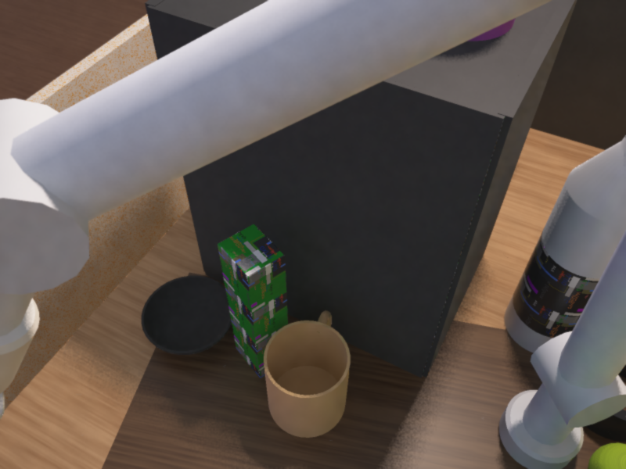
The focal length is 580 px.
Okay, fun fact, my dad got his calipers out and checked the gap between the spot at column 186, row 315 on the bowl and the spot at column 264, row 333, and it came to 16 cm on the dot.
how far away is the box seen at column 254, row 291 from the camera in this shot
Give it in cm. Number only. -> 55.5
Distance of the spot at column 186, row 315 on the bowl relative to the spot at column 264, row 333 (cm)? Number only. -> 16
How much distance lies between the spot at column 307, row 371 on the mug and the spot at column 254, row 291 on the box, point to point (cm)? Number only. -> 17.6
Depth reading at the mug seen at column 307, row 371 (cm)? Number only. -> 68.6
